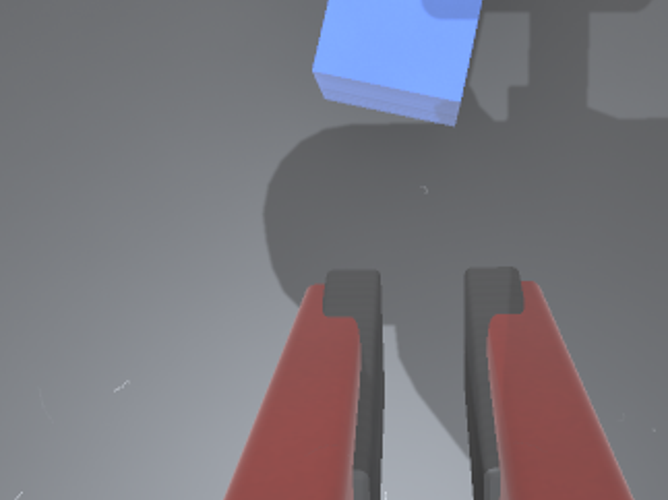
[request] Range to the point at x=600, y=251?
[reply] about 29.6 cm
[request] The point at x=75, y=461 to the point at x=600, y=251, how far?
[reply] about 16.1 cm
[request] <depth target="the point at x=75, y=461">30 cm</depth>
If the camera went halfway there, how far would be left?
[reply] 15 cm
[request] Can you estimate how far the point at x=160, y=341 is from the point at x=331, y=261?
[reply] about 5.3 cm
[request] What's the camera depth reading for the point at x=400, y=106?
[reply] about 28.4 cm
